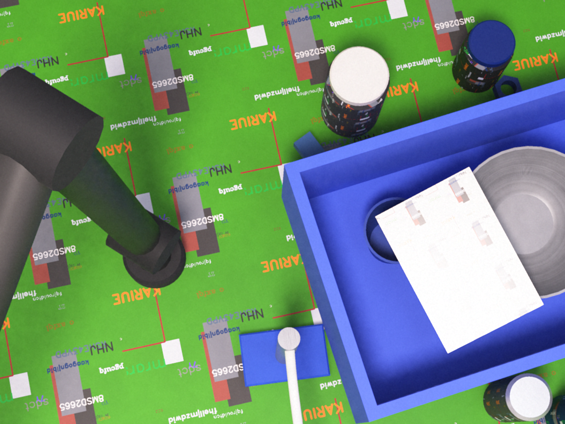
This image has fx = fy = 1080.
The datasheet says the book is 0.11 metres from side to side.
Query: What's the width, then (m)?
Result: 0.11 metres wide.
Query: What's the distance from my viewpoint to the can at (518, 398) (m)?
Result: Depth: 1.09 metres.
